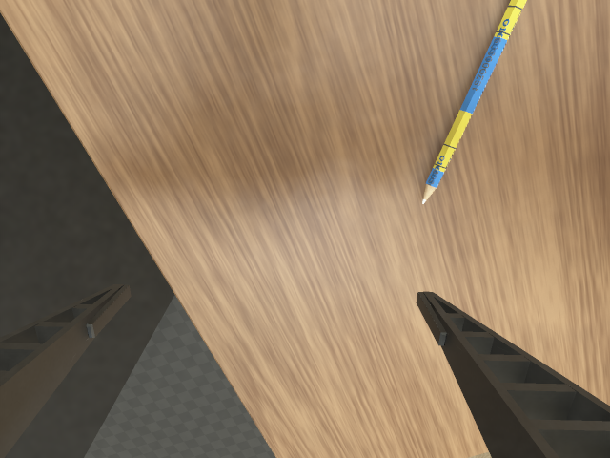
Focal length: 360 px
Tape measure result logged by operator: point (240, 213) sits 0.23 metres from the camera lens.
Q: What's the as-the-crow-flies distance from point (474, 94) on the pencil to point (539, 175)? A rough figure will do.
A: It comes to 0.07 metres.
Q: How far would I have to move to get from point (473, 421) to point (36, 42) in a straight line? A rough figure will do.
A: It comes to 0.4 metres.
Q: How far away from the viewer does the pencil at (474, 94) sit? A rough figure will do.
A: 0.2 metres from the camera.
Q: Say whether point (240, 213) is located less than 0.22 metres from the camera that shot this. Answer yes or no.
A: No.
